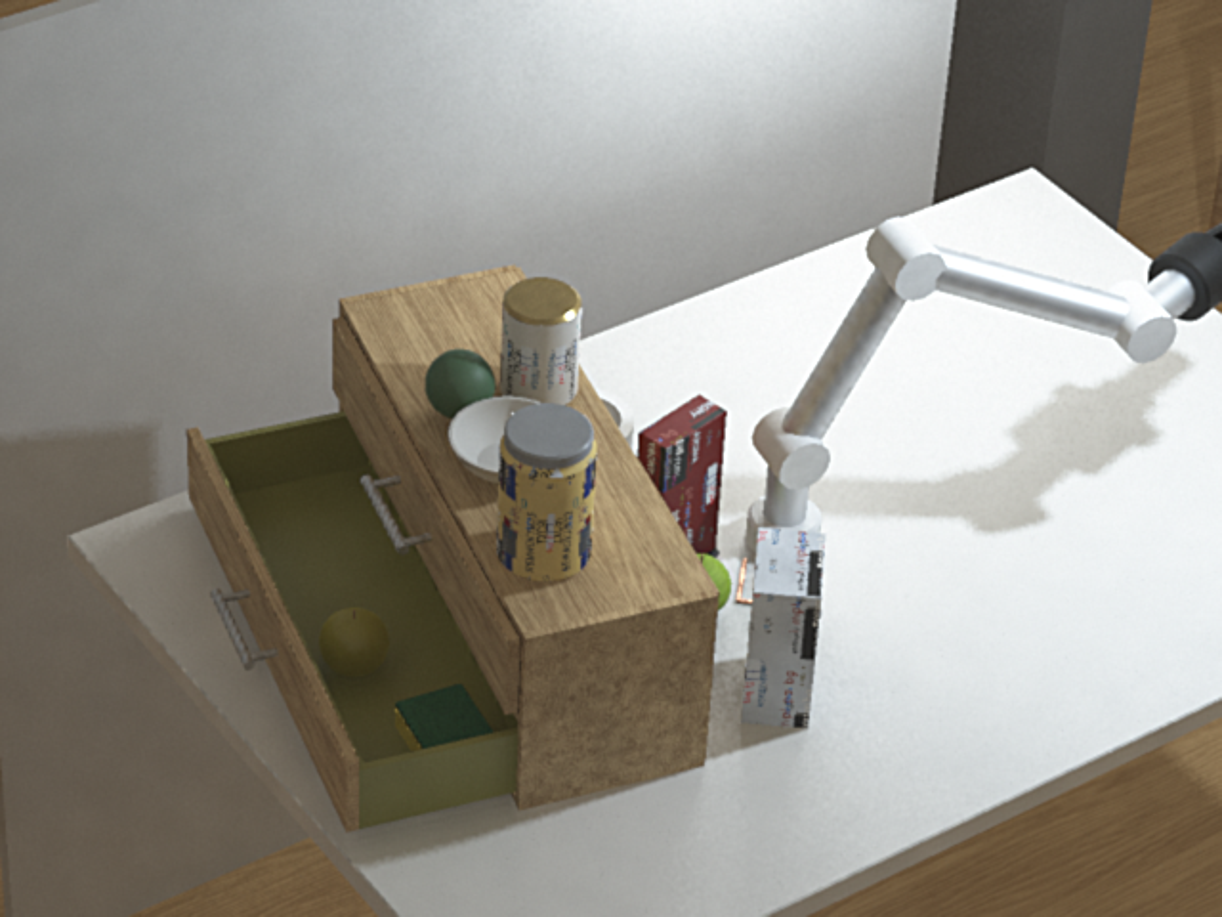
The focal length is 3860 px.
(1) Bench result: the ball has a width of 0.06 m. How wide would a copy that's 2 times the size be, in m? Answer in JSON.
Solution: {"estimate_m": 0.12}
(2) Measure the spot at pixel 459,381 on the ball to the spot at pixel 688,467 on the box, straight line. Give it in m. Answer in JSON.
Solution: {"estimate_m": 0.25}
